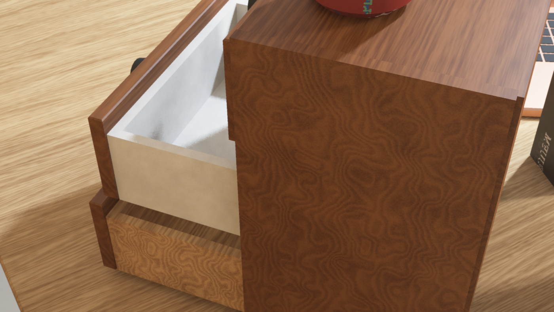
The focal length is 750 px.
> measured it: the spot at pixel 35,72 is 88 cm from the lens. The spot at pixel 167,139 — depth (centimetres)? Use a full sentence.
The camera sees the spot at pixel 167,139 at a depth of 61.3 cm.
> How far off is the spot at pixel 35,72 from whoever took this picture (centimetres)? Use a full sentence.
The distance between the lens and the spot at pixel 35,72 is 88 cm.
